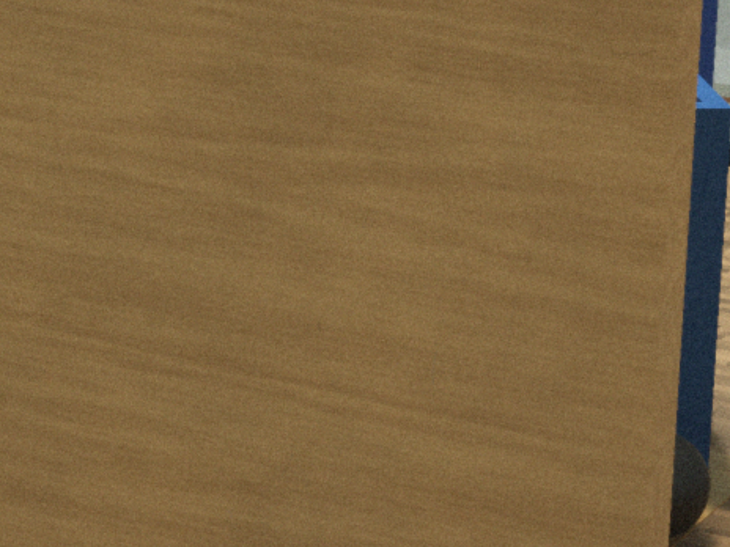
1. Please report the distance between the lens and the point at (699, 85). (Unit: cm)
~165.5cm
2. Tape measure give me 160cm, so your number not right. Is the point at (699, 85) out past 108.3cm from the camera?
yes
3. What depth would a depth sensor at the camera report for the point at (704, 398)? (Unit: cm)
~160cm
